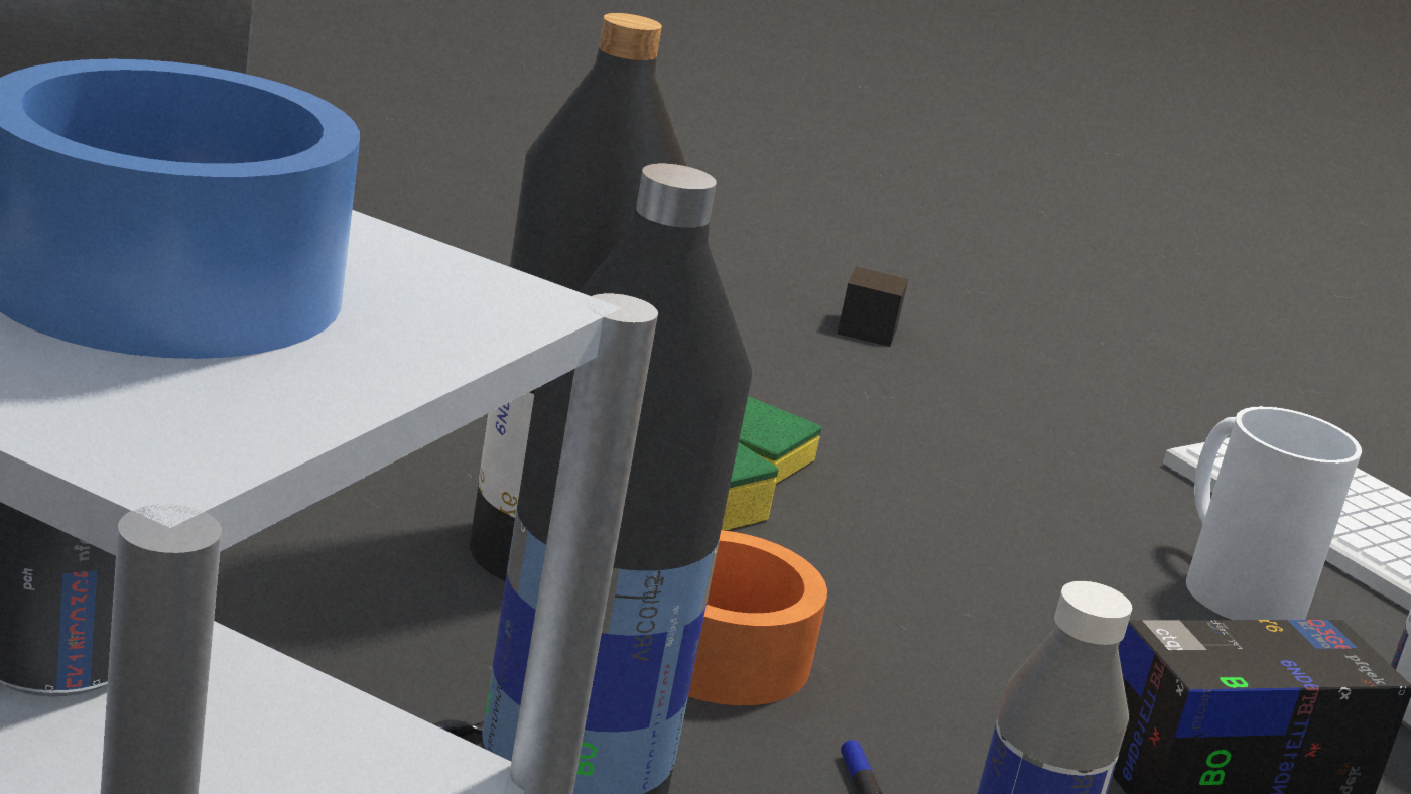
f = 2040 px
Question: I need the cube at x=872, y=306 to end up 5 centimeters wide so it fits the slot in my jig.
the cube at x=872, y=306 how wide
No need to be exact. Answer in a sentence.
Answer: I'd put it at 4 centimeters.

